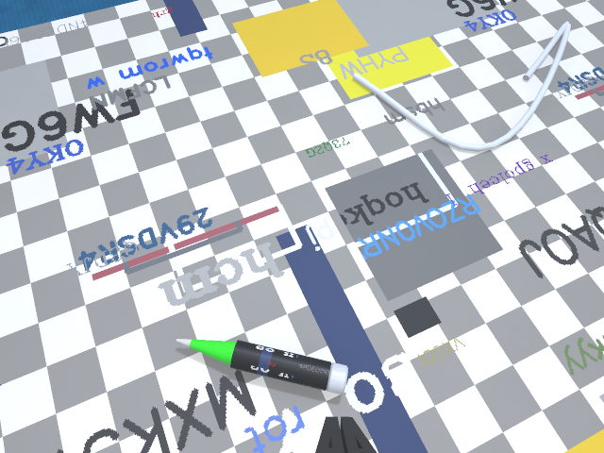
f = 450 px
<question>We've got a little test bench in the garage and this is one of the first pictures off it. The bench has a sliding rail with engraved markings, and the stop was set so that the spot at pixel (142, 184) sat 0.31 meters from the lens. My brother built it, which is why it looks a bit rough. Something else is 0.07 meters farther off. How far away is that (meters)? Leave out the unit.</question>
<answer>0.38</answer>
